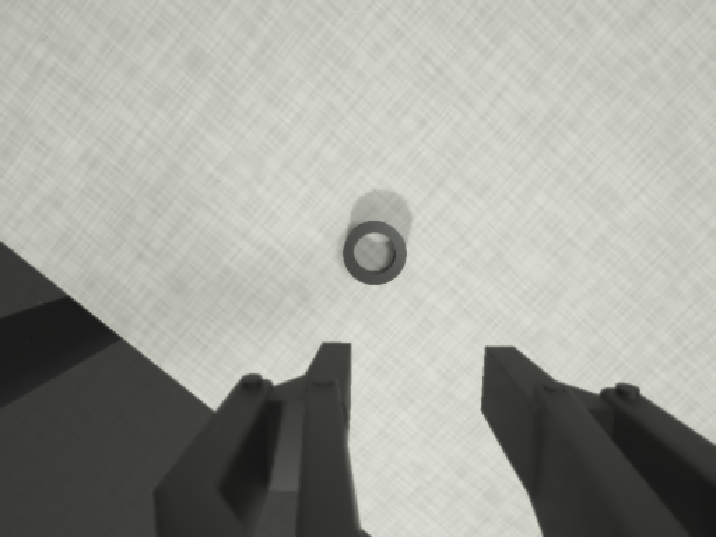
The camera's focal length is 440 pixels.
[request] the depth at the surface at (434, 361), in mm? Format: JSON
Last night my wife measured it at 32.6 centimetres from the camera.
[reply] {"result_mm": 326}
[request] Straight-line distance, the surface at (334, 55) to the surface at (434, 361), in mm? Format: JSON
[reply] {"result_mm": 226}
